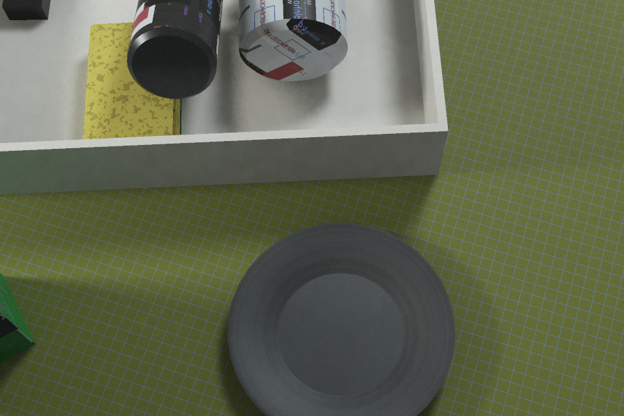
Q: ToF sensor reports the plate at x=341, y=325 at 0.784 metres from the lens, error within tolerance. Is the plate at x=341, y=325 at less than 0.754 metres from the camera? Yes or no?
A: No
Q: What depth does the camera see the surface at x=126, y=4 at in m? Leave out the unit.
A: 0.922
